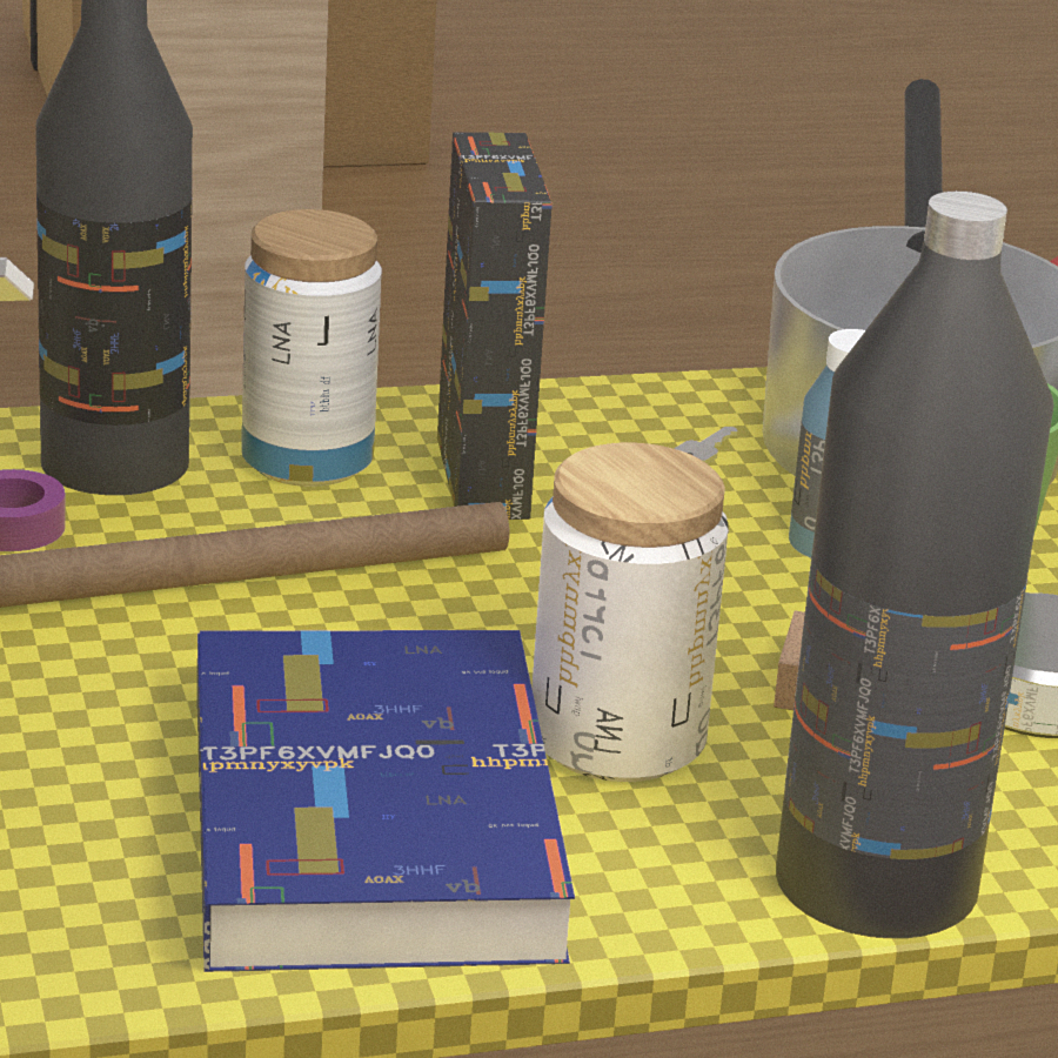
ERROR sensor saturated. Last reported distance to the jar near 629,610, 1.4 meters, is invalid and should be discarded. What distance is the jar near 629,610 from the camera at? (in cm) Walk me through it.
True span: about 15.0 cm
Edges: (610, 779), (644, 443)
Span in the image = sqrt((644 - 610)^2 + (779 - 443)^2) = 338 px
Focal length: about 3100 px
Distance from the camera = focal length * true span / span in the image = 3100 * 15.0 / 338 = 137.6 cm
